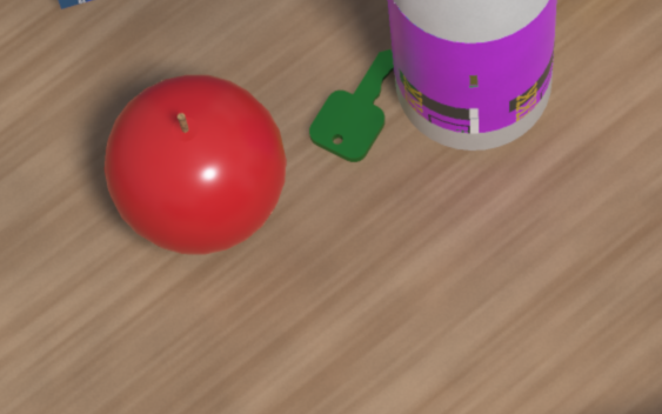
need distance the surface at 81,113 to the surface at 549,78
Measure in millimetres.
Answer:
175 mm
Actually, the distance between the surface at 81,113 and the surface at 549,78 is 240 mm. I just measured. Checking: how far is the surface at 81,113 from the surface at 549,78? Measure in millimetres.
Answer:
240 mm
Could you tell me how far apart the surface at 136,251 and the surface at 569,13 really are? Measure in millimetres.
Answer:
254 mm
